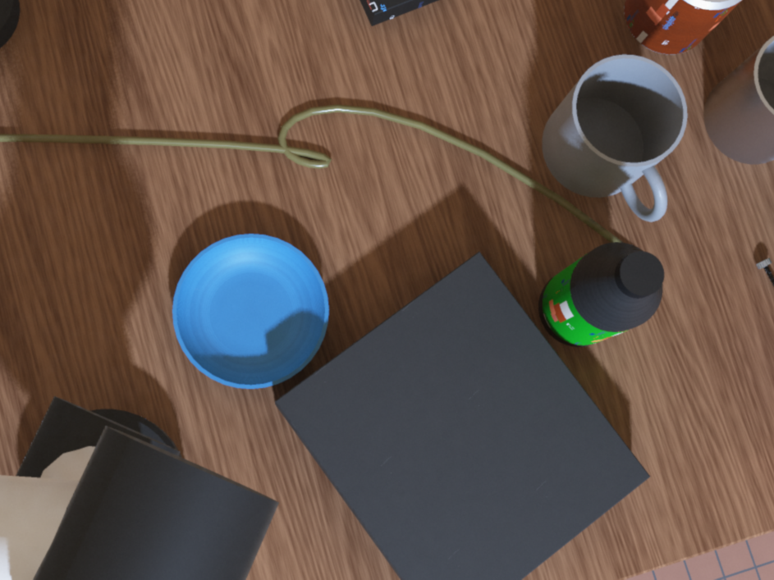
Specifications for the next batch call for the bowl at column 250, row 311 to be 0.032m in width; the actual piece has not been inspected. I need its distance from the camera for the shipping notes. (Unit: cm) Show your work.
Real span: about 12.0 cm
Opposite edges: (195, 366), (306, 256)
Apparent span = sqrt((306 - 195)^2 + (366 - 256)^2) = 156 px
Focal length: about 1210 px
Depth = focal length * real span / apparent span = 1210 * 12.0 / 156 = 93.1 cm
